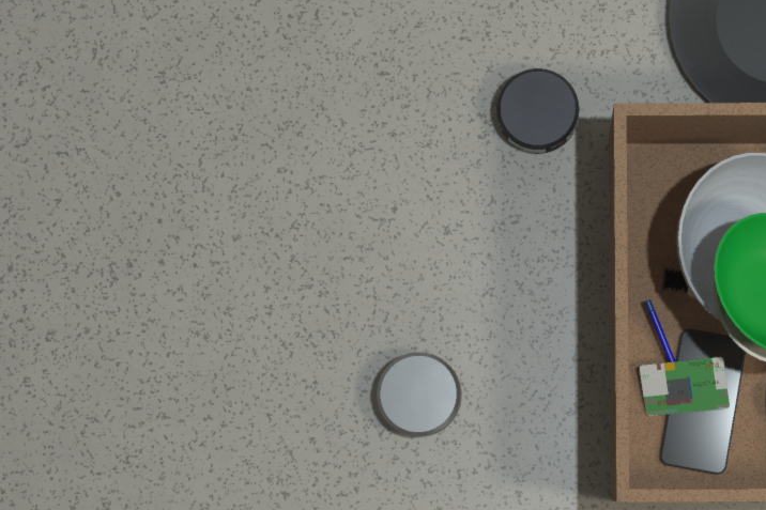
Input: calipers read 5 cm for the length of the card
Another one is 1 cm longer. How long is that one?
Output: 6 cm
